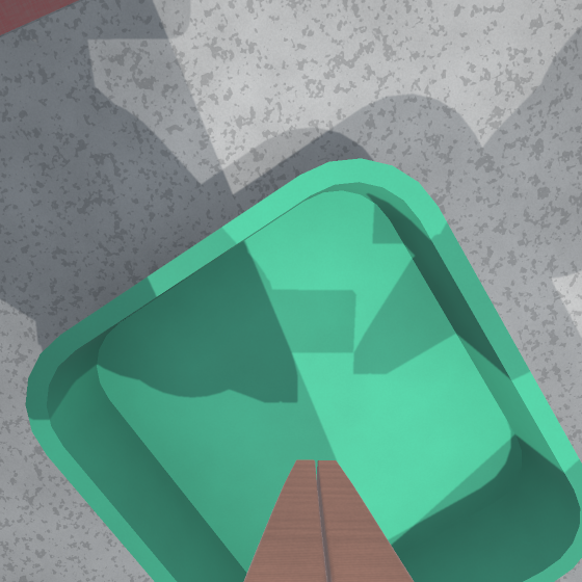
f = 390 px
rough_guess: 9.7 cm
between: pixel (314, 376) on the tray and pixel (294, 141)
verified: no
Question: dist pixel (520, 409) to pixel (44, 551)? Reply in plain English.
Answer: It's about 24.6 cm.

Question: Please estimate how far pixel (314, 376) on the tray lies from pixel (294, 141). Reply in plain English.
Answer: 10.8 cm or so.

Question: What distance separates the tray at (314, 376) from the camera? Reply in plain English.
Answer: 18.6 cm, roughly.

